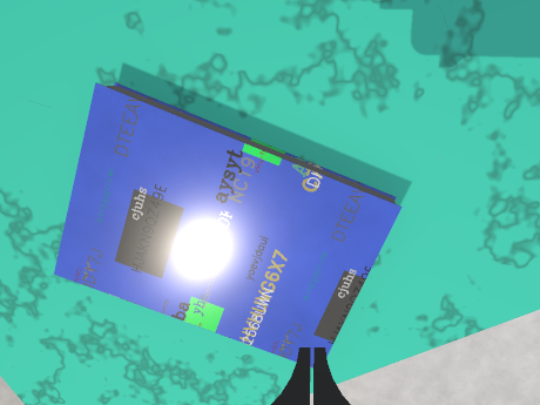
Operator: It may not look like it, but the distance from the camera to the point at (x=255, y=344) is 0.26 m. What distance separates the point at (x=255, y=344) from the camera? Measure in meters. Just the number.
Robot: 0.26
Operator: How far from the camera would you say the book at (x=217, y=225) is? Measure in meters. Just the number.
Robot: 0.24
